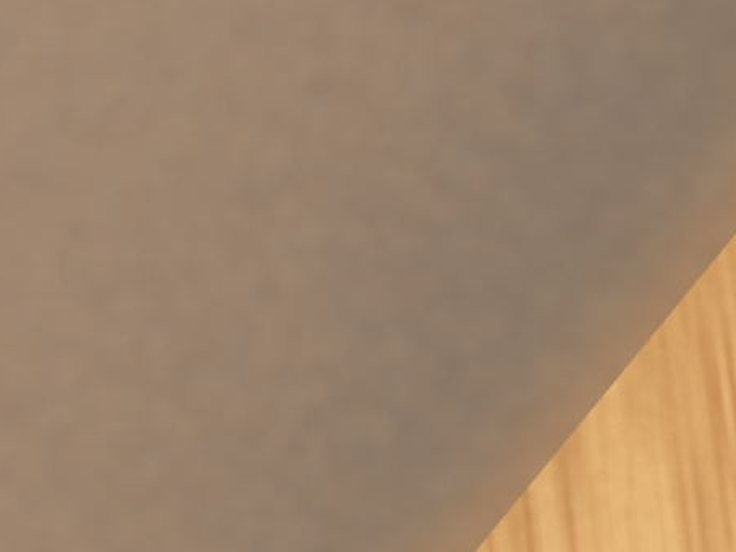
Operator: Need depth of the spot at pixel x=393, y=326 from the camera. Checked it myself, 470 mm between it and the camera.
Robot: 470 mm
